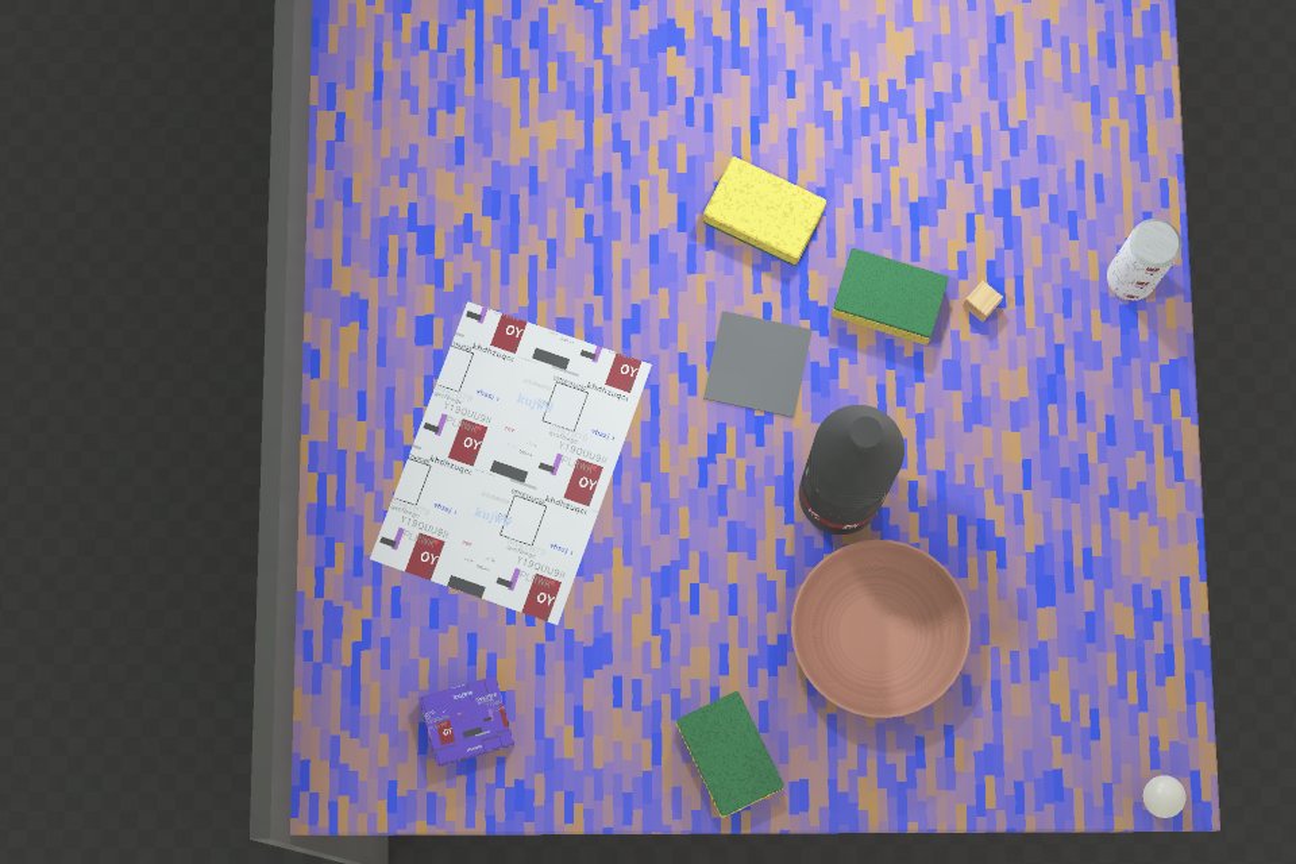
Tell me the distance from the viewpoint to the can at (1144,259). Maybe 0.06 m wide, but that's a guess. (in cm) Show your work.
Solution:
Physical span ≈ 5.1 cm
Opposite edges: (1124, 244), (1163, 274)
Apparent span = √((1163 − 1124)² + (274 − 244)²) = 49 px
Focal length ≈ 2370 px
Distance = focal length × physical span ÷ apparent span = 2370 × 5.1 ÷ 49 = 246.7 cm
